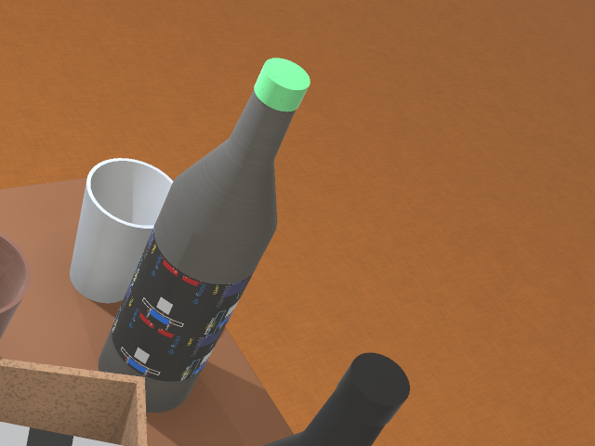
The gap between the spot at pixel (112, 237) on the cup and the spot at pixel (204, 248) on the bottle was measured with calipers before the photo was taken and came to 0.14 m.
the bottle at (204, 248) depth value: 0.694 m.
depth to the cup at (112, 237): 0.808 m.
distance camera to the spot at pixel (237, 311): 1.834 m.
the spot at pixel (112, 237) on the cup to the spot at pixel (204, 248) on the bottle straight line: 0.14 m.
